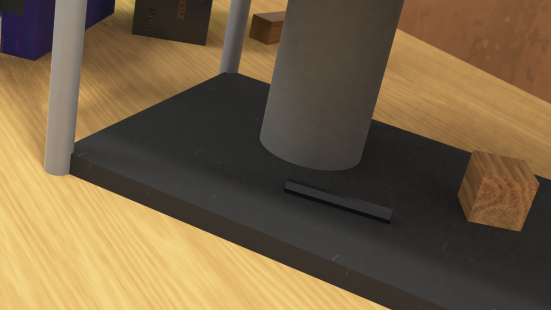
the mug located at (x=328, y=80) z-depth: 44 cm
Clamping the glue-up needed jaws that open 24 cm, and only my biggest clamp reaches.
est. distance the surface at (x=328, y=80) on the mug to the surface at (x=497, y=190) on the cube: 12 cm
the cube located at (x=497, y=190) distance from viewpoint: 43 cm
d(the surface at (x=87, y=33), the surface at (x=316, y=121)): 30 cm
